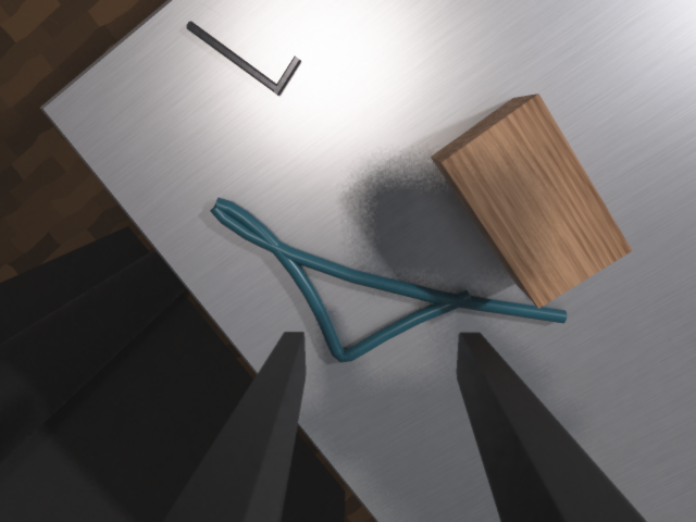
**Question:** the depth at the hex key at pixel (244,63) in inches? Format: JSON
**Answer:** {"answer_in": 8}

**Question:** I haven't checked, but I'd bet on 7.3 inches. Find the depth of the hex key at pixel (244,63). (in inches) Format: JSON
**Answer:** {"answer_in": 8}

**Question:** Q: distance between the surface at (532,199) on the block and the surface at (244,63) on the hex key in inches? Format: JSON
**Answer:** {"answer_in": 5.1}

